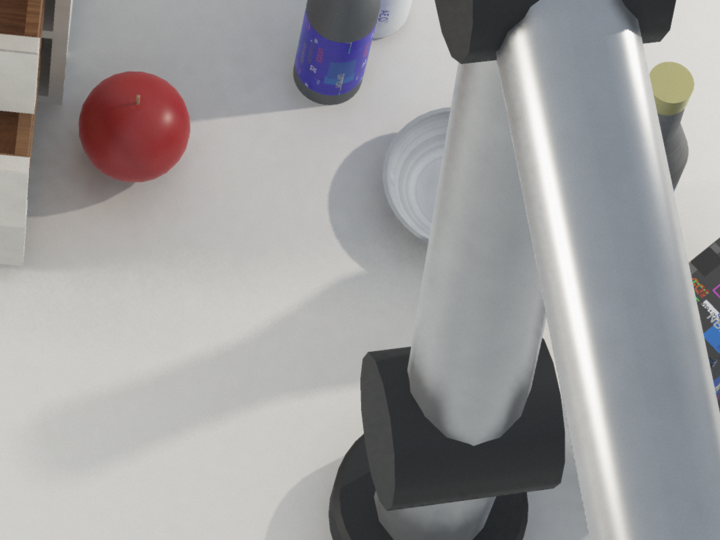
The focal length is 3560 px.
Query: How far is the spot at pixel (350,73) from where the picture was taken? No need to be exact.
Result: 2.5 m
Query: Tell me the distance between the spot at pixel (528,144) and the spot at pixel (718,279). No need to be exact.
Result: 0.5 m
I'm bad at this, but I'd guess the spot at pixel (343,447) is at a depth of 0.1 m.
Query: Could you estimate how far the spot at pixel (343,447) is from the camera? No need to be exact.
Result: 2.4 m
